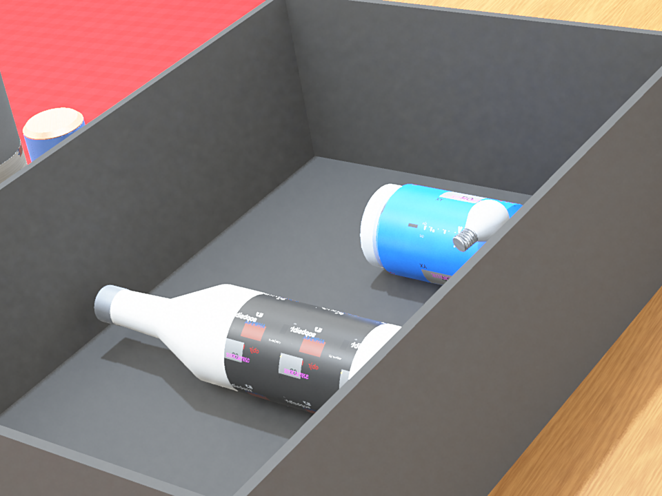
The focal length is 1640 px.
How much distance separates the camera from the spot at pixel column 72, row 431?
The camera is 122.9cm from the spot at pixel column 72, row 431.
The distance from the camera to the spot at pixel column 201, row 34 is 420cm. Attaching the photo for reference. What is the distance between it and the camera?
I'll go with the given 420cm.
